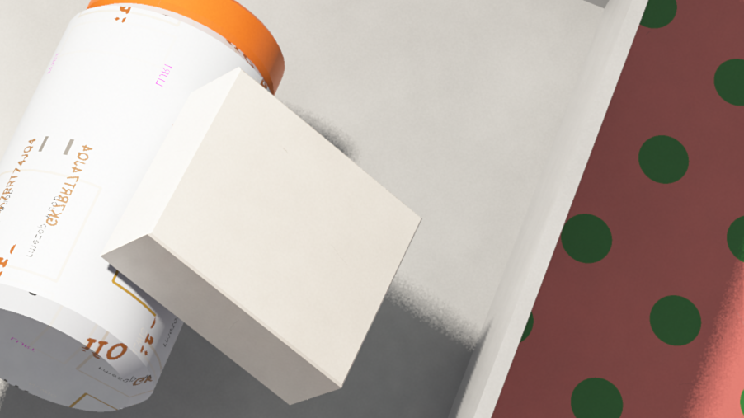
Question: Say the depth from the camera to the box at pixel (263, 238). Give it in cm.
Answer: 81.1

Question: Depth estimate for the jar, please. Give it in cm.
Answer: 83

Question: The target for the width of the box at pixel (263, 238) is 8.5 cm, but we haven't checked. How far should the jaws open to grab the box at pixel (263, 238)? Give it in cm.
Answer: 9

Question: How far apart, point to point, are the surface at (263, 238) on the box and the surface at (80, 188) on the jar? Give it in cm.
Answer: 6.5

